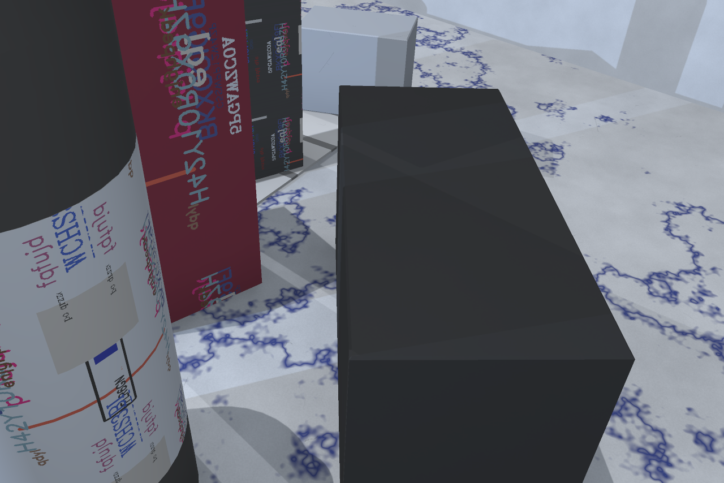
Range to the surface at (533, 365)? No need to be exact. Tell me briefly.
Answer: Somewhere near 7 inches.
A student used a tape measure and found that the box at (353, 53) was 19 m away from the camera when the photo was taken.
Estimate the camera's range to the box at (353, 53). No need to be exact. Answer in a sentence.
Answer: Roughly 19 inches. The 19 m figure must have the wrong number or unit.
